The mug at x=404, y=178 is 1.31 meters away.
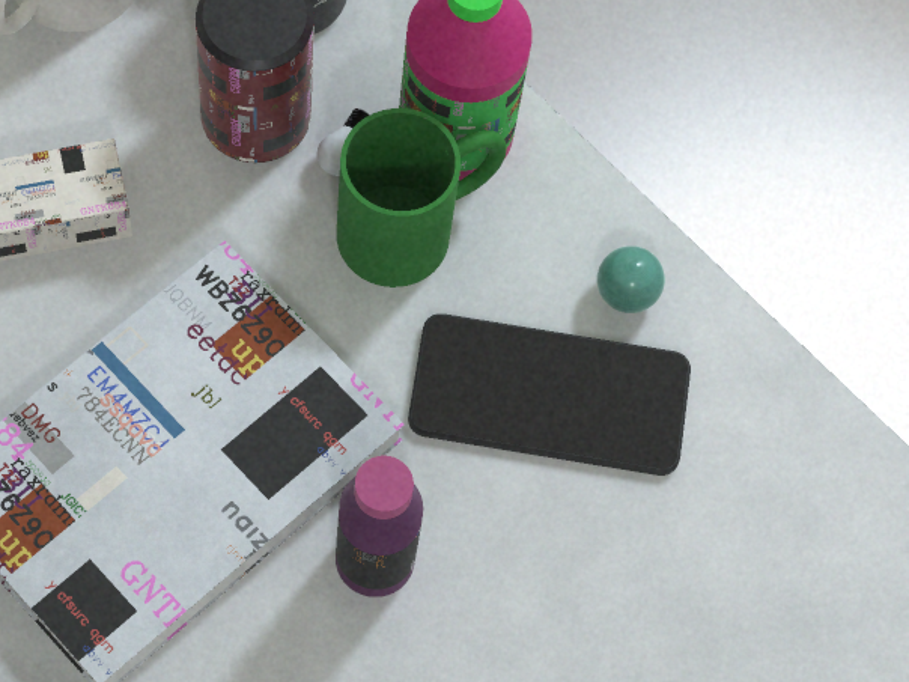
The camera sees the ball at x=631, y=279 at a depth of 1.27 meters.
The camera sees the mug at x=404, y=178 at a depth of 1.31 meters.
